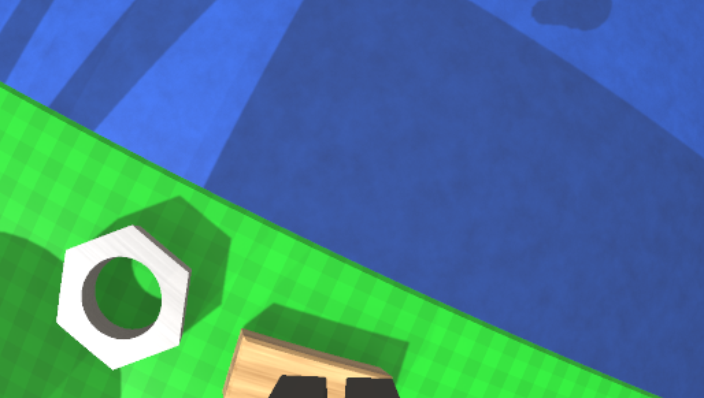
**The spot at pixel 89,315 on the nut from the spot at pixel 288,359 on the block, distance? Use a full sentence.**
The spot at pixel 89,315 on the nut and the spot at pixel 288,359 on the block are 6.3 cm apart.

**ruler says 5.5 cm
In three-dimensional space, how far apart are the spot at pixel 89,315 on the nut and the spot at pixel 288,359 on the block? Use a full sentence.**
As the crow flies, the spot at pixel 89,315 on the nut to the spot at pixel 288,359 on the block is 5.5 cm.

